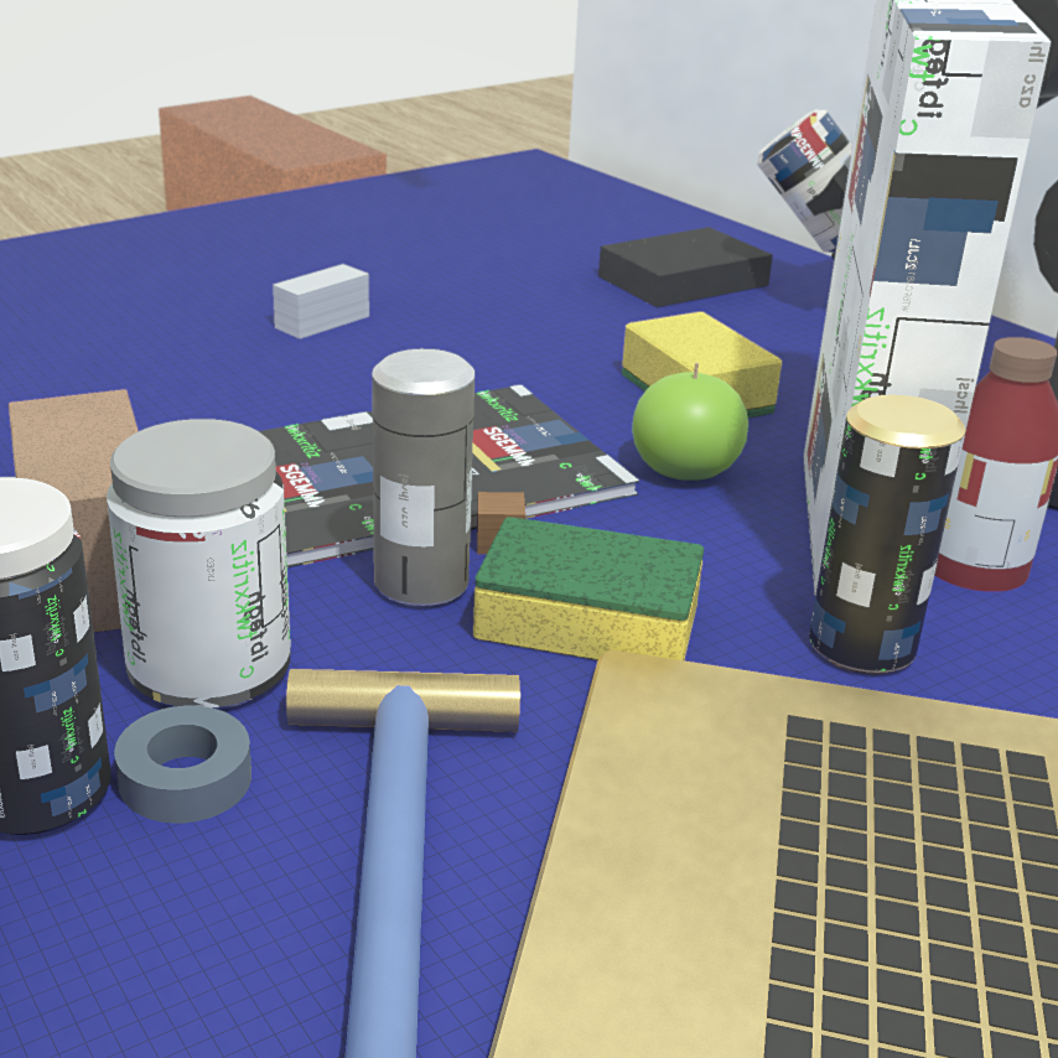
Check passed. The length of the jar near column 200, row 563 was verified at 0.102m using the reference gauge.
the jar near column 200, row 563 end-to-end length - 0.102m
